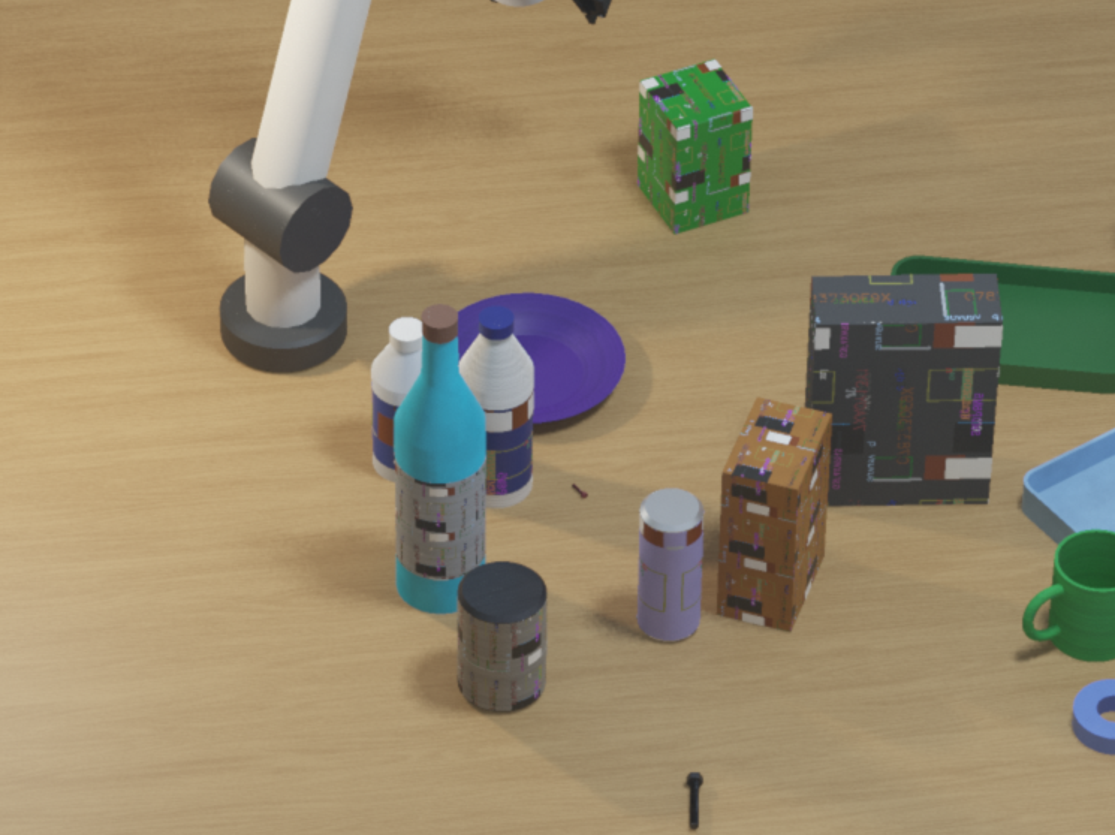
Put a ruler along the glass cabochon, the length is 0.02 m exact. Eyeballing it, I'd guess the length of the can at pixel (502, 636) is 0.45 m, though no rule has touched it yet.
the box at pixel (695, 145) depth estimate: 5.48 m
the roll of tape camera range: 5.06 m
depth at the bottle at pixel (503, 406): 5.18 m
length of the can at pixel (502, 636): 0.13 m
